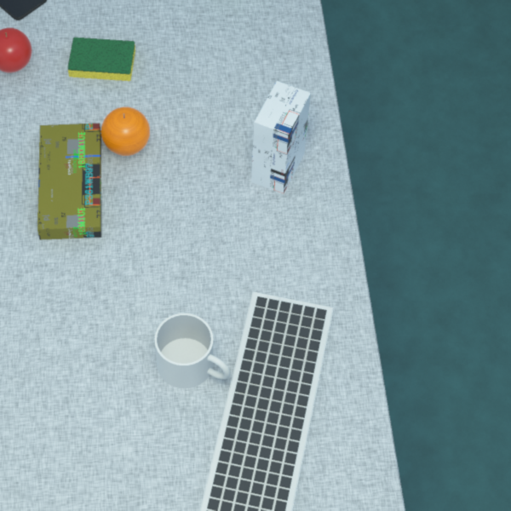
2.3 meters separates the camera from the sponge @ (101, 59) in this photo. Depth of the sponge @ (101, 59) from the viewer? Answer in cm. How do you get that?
Depth = 230.0 cm (as stated)
So the depth is 230.0 cm.
